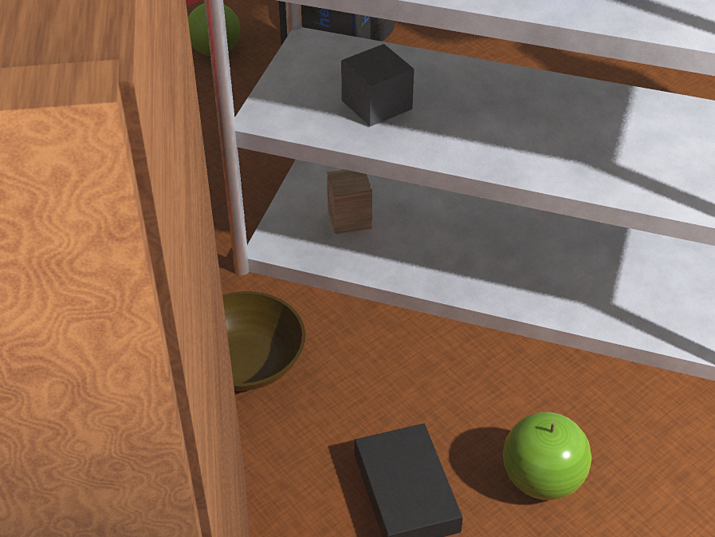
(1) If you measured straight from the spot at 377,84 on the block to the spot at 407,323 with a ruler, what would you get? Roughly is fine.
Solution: approx. 0.22 metres
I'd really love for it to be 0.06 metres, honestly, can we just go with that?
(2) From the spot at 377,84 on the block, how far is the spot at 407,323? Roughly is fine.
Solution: approx. 0.22 metres
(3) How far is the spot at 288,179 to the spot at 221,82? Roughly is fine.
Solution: approx. 0.24 metres
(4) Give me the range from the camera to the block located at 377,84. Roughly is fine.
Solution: approx. 0.91 metres
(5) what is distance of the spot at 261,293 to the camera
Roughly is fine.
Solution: approx. 0.99 metres
